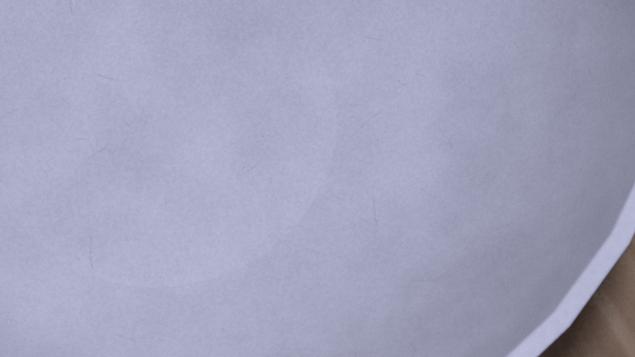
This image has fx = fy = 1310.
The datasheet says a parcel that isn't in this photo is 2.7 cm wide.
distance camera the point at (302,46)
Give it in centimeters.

Approximately 29.1 cm.

